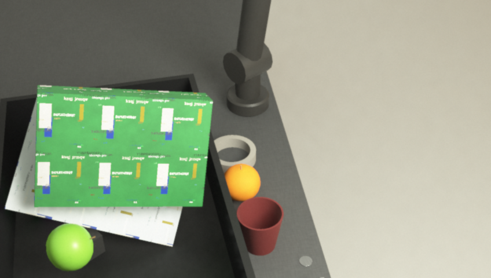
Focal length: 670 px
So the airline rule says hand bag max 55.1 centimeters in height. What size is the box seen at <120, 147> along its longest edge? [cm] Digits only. 27.8
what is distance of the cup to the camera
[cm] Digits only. 123
